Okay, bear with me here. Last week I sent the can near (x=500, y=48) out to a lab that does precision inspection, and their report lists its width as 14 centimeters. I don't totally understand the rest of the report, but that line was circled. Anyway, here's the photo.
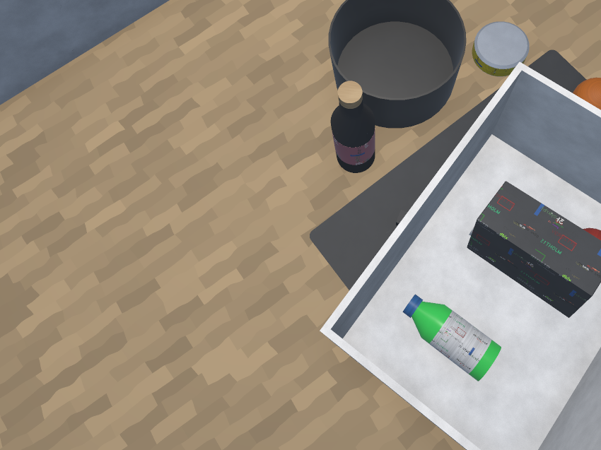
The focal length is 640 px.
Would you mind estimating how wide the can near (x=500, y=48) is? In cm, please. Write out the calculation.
True size = 14.0 cm (from the question)
So the width is 14.0 cm.
